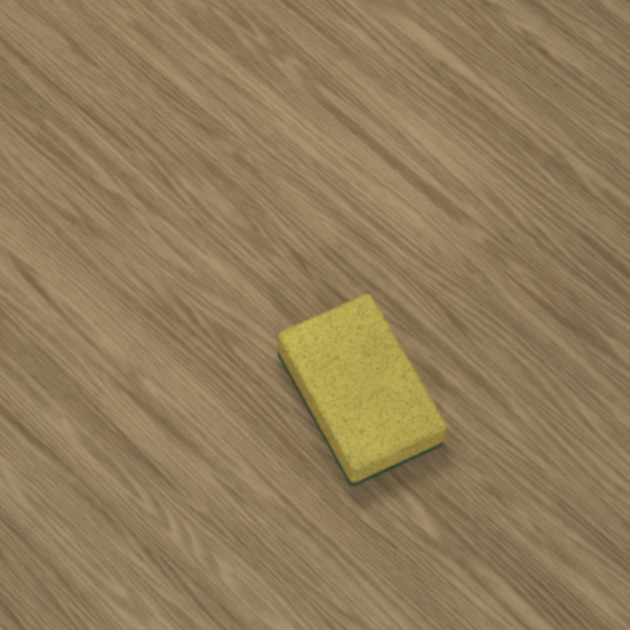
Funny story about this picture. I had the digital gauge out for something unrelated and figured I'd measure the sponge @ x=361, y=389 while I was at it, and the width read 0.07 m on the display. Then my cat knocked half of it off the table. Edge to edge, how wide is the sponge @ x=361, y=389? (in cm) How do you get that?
Real size = 7.0 cm (as stated)
There's nothing to calculate: the width is 7.0 cm.
